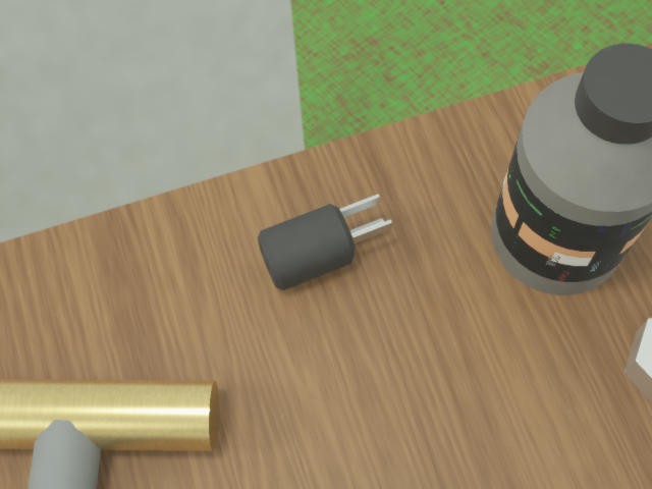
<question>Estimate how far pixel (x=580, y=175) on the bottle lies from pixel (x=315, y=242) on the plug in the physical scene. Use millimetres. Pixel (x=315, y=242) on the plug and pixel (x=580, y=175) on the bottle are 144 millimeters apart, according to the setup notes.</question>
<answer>I get 144 millimeters.</answer>
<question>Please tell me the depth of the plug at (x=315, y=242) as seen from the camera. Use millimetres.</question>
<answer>482 millimeters.</answer>
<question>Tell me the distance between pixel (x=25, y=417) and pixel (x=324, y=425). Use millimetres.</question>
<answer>It comes to 149 millimeters.</answer>
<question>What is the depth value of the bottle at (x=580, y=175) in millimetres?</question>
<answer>404 millimeters.</answer>
